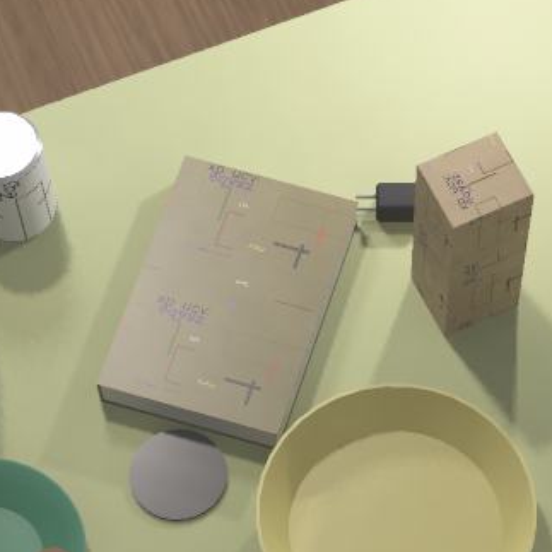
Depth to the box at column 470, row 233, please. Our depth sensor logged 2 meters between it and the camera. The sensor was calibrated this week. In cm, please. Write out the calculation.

Distance ≈ 200.0 cm (from the question)
So the depth is 200.0 cm.
